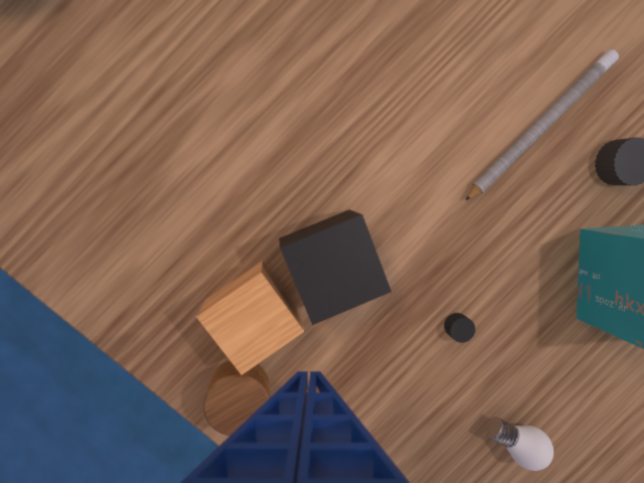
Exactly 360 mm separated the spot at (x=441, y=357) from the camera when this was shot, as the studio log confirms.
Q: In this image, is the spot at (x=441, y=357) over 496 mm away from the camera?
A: no
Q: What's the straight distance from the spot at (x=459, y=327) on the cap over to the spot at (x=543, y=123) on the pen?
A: 171 mm
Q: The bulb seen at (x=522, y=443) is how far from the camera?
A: 349 mm
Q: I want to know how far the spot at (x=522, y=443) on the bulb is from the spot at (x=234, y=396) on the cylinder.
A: 234 mm
